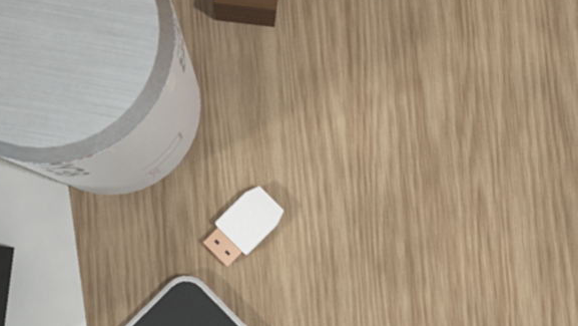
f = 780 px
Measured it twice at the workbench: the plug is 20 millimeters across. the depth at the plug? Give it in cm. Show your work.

Physical size = 2.0 cm (as stated)
Endpoints: (227, 210), (259, 242)
Size in pixels = sqrt((259 - 227)^2 + (242 - 210)^2) = 45 px
Depth = focal length * physical size / size in pixels = 780 * 2.0 / 45 = 34.7 cm
